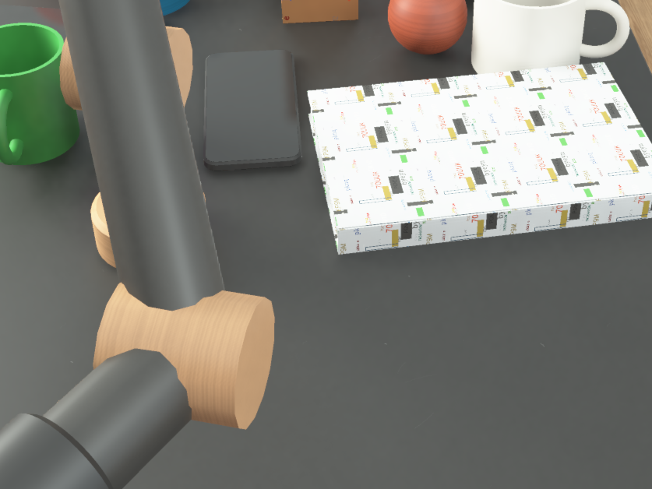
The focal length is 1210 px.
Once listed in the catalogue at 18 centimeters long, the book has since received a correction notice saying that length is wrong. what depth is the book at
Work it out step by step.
True size ≈ 24.3 cm
Edges: (321, 172), (645, 134)
Size in pixels = sqrt((645 - 321)^2 + (172 - 134)^2) = 326 px
Depth = focal length * true size / size in pixels = 1210 * 24.3 / 326 = 90.2 cm
